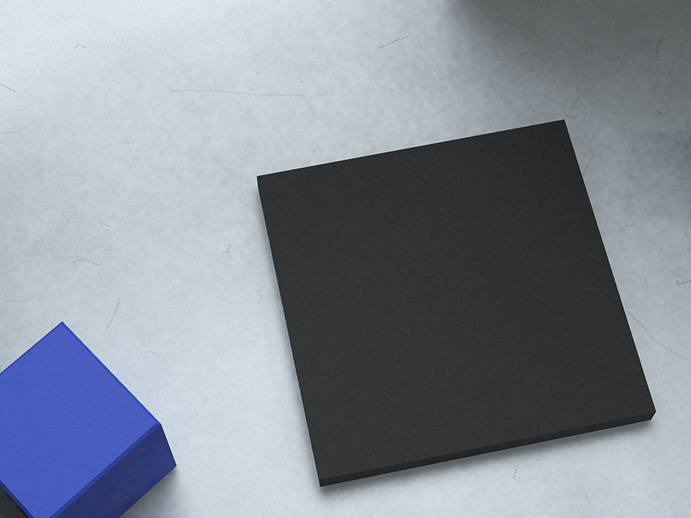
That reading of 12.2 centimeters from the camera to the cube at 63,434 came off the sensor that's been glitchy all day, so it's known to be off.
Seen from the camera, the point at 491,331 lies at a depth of 42.6 centimeters.
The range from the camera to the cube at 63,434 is 37.8 centimeters.
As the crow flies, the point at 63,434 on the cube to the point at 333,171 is 12.4 centimeters.
